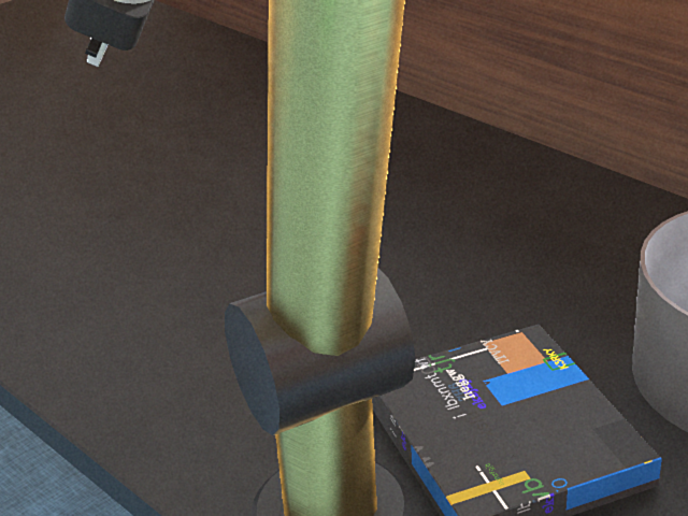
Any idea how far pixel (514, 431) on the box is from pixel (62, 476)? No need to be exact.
114 centimetres
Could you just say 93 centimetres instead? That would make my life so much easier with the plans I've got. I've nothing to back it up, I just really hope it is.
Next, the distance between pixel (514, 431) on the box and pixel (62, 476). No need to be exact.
114 centimetres
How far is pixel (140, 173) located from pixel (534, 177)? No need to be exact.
38 centimetres
